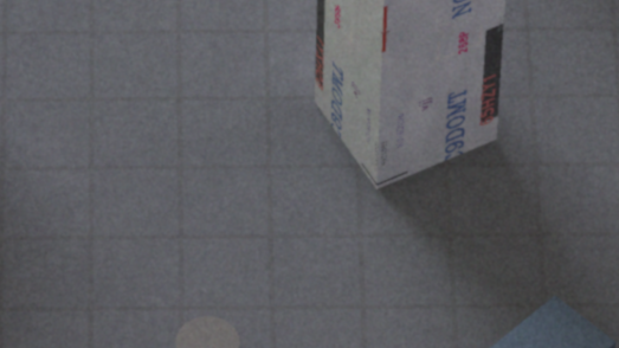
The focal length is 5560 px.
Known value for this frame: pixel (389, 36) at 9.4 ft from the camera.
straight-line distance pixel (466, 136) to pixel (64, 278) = 0.8 ft
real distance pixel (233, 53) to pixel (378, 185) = 0.4 ft
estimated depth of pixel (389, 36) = 9.4 ft
